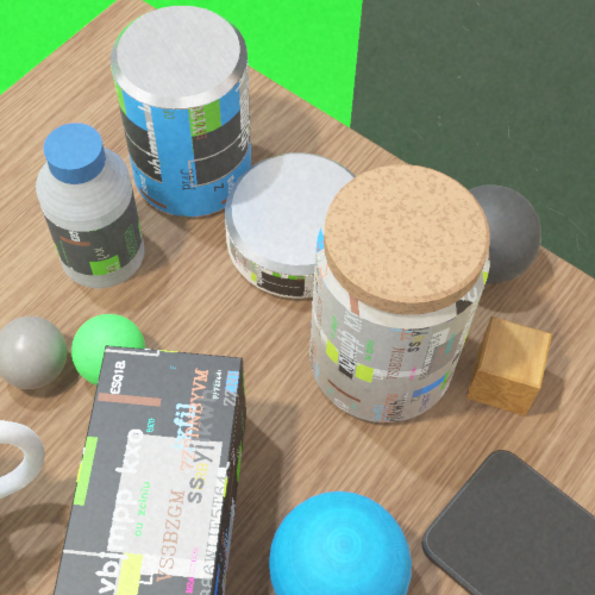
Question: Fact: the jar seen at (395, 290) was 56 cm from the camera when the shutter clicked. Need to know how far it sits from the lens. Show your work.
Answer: Distance from the camera = 56.0 cm (given)
There's nothing to calculate: the depth is 56.0 cm.
